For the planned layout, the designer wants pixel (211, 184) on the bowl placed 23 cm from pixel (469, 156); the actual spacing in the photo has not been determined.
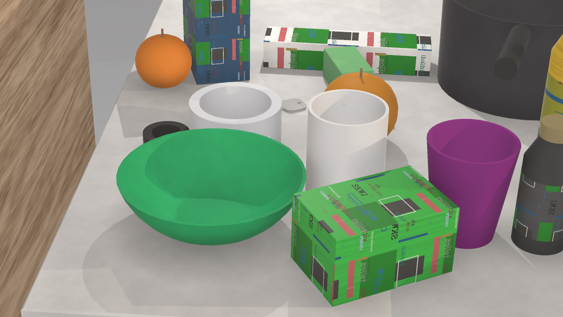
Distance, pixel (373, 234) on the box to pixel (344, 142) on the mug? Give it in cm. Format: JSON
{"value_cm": 12.6}
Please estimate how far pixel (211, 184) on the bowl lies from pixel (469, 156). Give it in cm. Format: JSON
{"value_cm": 25}
